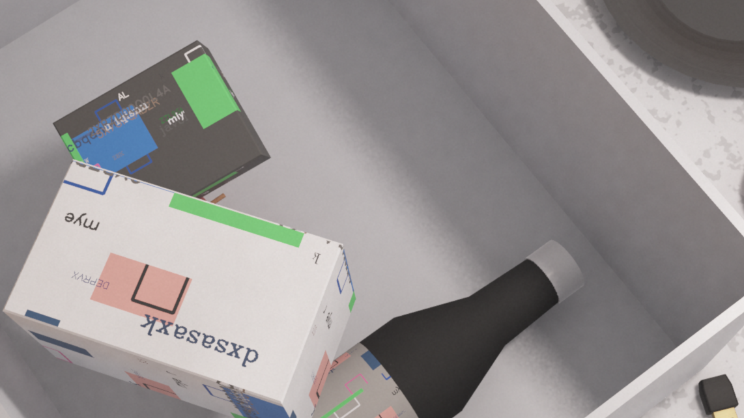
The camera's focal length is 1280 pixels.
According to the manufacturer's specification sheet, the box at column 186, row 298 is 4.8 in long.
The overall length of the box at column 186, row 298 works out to 4.8 in.
